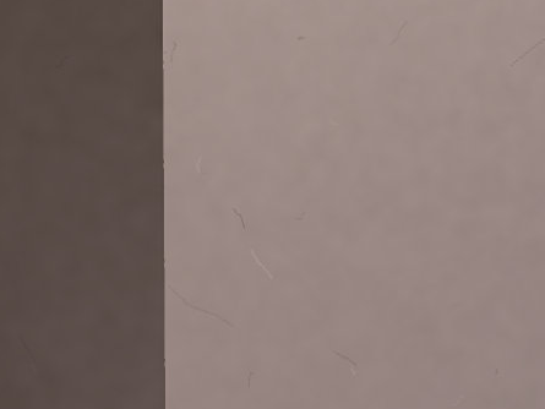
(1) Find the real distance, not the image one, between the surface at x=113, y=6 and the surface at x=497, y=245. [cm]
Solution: ~9.5 cm
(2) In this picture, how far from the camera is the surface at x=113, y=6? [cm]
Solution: ~75.3 cm
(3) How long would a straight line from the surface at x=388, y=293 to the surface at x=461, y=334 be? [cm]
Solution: ~2.1 cm
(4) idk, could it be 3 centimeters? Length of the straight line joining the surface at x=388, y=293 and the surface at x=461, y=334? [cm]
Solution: ~2.1 cm
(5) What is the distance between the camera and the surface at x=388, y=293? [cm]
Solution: ~79.9 cm
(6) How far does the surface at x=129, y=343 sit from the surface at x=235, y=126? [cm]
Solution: ~4.2 cm
